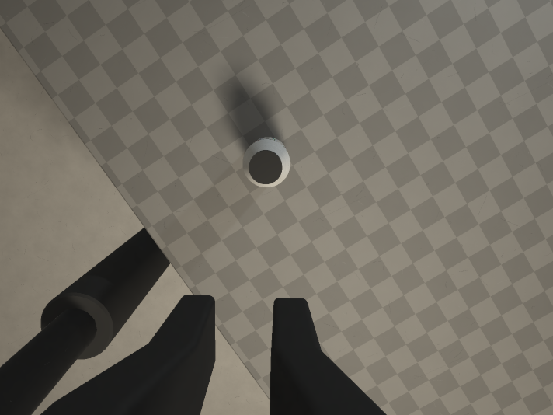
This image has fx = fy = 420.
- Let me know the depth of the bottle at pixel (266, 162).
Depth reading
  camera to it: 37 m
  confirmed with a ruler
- 37 m can't be right. It looks like about 37 cm.
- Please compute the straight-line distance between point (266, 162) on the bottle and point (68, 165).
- 120.3 cm
